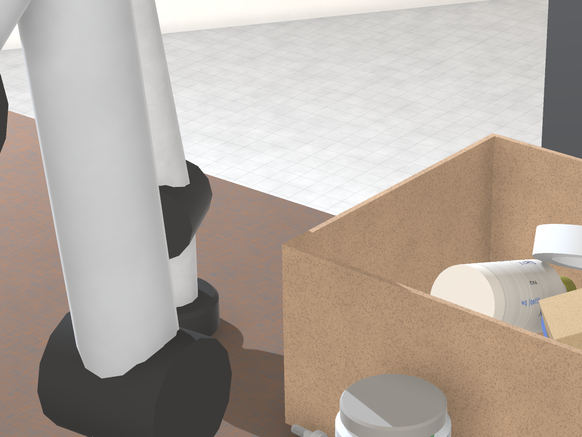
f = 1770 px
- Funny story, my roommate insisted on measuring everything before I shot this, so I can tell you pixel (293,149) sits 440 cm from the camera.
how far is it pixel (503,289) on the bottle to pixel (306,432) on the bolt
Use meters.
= 0.25
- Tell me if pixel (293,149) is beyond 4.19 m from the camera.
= yes
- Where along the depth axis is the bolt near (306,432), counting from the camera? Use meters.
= 1.76
